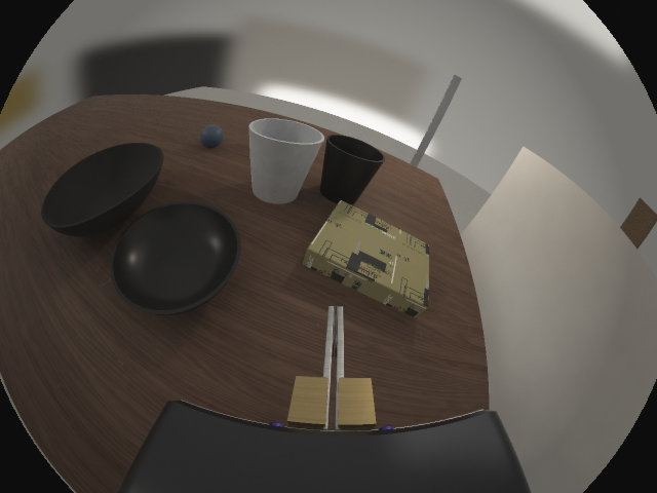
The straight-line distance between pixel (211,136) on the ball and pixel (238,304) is 0.29 meters.
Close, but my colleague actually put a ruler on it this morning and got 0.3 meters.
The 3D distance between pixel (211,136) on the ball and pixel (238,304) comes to 0.3 meters.
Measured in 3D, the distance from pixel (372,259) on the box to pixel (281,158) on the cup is 0.14 meters.
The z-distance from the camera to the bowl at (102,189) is 0.19 meters.
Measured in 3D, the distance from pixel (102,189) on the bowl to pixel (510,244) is 0.82 meters.
